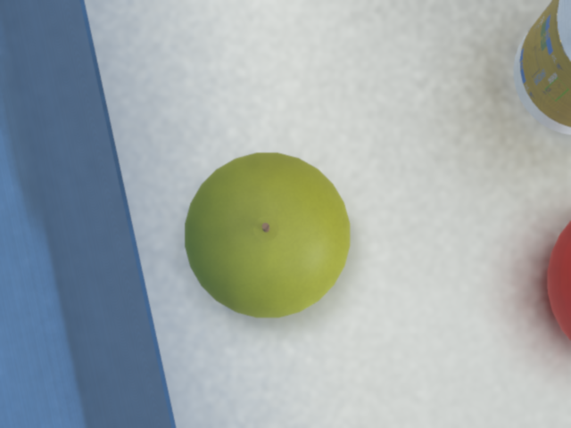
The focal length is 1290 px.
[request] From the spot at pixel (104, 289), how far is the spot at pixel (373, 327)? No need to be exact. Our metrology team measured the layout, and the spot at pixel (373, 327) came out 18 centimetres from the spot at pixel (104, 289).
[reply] 18 centimetres.
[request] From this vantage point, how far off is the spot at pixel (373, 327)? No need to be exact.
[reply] 44 centimetres.
